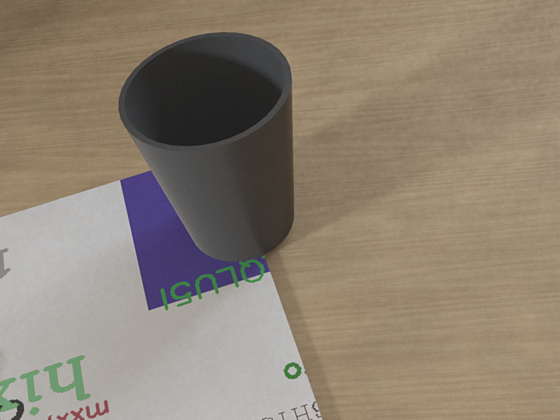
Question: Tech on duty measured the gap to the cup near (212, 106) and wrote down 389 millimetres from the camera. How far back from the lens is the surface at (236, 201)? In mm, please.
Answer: Relative to the camera, the surface at (236, 201) sits at a depth of 352 millimetres.

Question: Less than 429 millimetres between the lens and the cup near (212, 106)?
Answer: Yep

